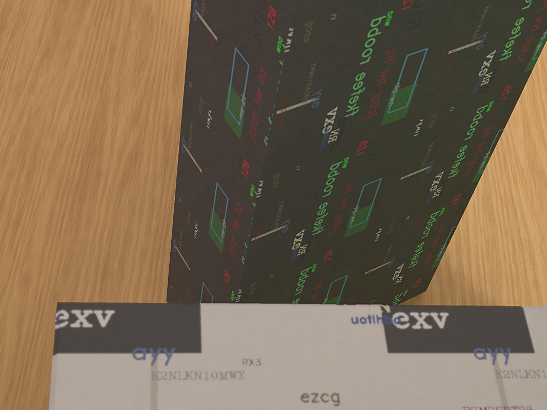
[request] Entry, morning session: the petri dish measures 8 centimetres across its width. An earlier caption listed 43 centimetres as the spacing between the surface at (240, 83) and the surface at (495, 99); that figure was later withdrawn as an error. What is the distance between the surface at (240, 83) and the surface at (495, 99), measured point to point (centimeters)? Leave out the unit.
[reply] 8.3
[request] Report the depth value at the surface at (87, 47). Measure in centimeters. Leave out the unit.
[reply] 41.5
